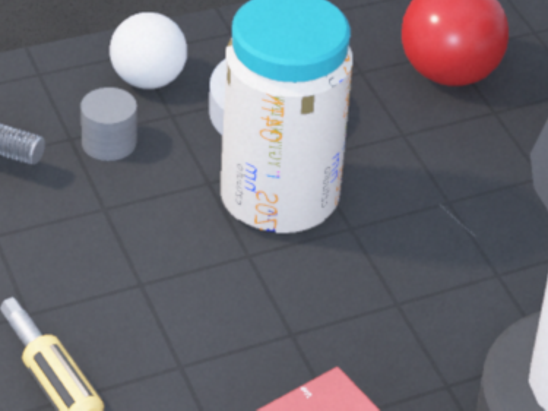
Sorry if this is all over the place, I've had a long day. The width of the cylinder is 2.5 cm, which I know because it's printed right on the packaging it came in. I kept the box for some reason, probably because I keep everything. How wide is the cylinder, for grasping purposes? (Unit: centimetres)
2.5 cm.
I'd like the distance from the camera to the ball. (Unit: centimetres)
92.6 cm.
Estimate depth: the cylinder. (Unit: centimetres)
89.2 cm.
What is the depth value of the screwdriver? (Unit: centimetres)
78.3 cm.
